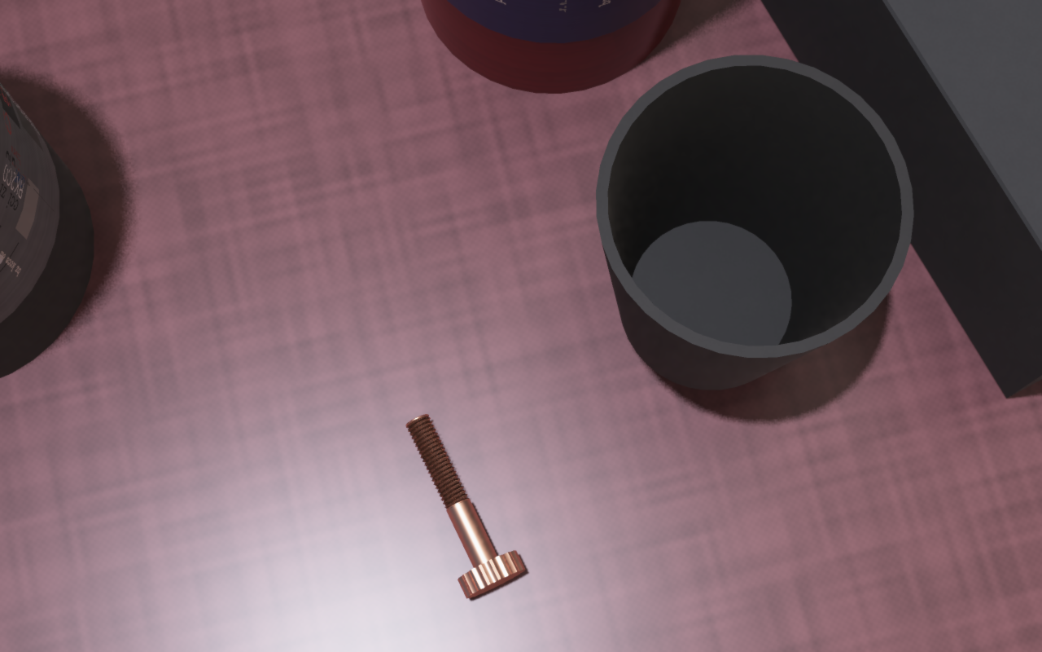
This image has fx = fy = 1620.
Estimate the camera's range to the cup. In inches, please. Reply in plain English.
The camera is separated from the cup by 19.6 in.

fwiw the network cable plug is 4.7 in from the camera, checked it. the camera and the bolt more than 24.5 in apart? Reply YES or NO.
NO.

